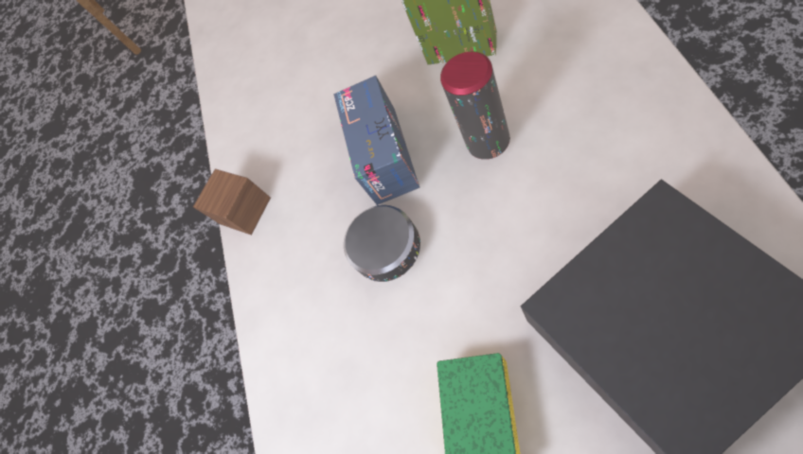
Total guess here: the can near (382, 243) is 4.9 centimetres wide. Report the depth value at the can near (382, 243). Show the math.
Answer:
Real size ≈ 8.8 cm
Edges: (355, 216), (408, 269)
Size in the image = √((408 − 355)² + (269 − 216)²) = 75 px
Focal length ≈ 540 px
Distance = focal length × real size / size in the image = 540 × 8.8 / 75 = 63.4 cm
